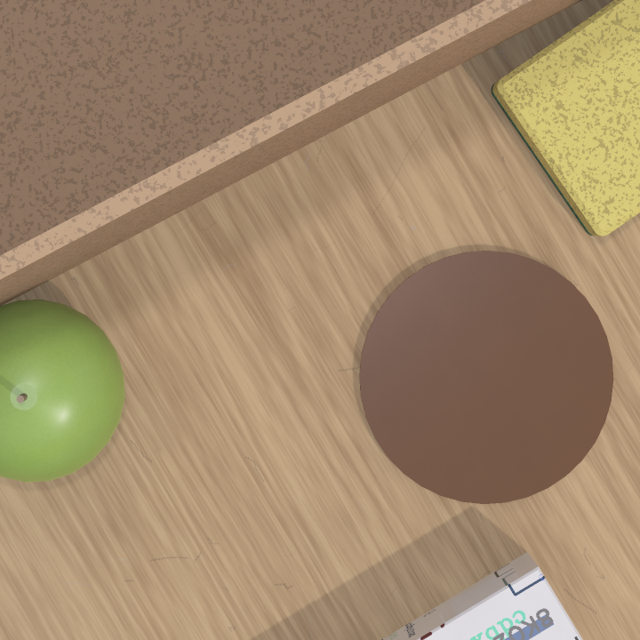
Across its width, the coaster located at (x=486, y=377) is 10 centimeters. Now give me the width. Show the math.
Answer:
Actual span = 10.0 cm (given)
So the width is 10.0 cm.
